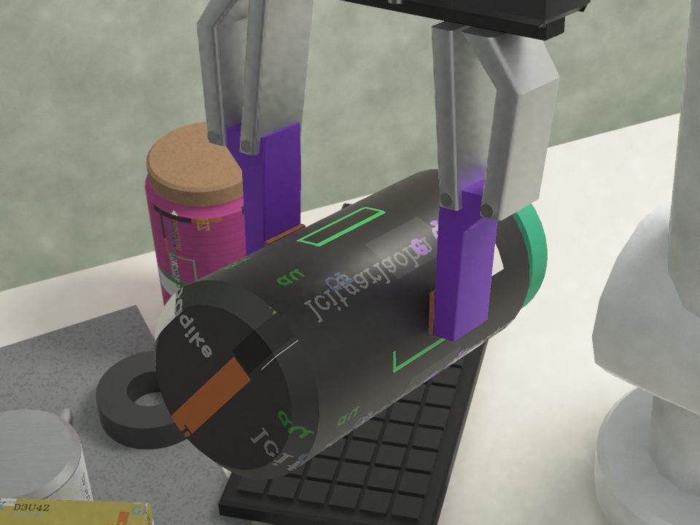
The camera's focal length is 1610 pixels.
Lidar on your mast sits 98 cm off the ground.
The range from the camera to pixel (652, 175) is 121.7 cm.
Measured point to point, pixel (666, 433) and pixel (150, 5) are 65.7 cm apart.
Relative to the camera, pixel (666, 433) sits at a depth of 91.4 cm.
